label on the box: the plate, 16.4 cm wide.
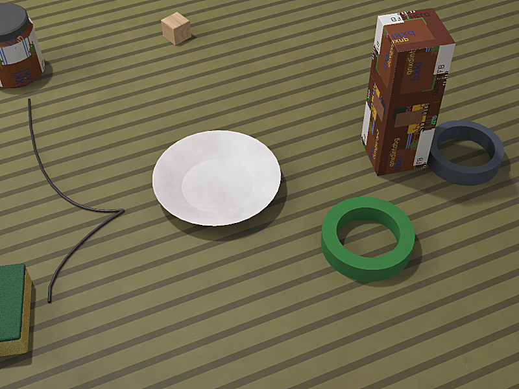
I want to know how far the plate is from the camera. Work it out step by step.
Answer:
Real size ≈ 16.4 cm (from the question)
Opposite edges: (152, 177), (280, 177)
Size in pixels = 280 - 152 = 128 px
Focal length ≈ 730 px
Distance = focal length × real size / size in pixels = 730 × 16.4 / 128 = 93.5 cm
